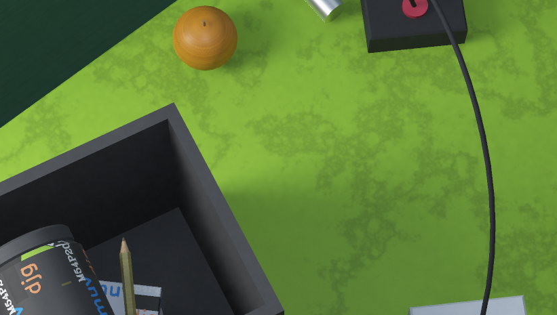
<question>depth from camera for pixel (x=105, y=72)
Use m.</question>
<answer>1.76 m</answer>
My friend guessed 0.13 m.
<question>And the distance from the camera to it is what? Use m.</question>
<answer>1.76 m</answer>
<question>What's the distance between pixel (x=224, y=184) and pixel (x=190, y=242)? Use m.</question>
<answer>0.07 m</answer>
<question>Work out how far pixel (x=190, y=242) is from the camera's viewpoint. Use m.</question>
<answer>1.7 m</answer>
